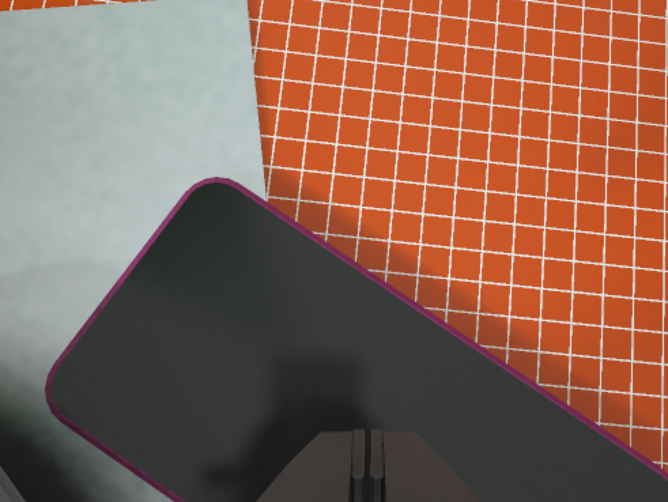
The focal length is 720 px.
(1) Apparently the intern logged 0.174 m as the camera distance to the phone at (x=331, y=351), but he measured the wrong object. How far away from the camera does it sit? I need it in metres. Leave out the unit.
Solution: 0.191
